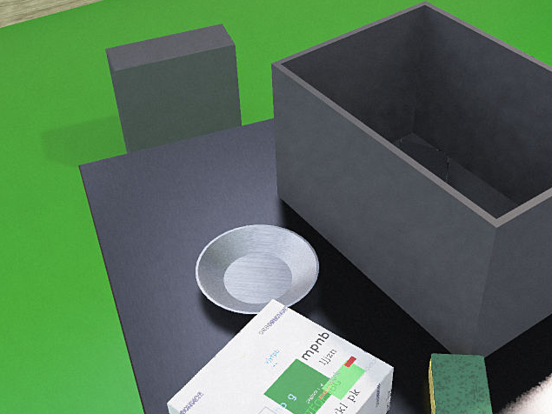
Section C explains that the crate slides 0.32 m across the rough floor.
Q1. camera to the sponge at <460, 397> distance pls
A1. roughly 0.834 m

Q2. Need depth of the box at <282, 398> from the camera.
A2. roughly 0.792 m

